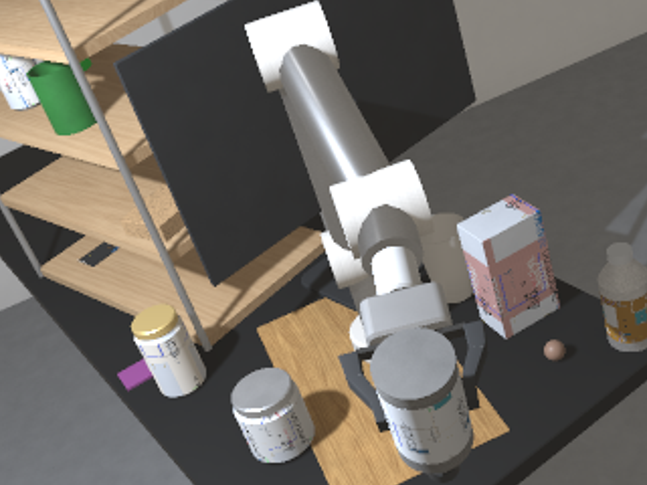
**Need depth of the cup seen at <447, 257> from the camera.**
136.4 centimeters

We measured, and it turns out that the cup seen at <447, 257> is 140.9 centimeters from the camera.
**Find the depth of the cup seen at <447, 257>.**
140.9 centimeters

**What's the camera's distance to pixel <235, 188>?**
139.1 centimeters

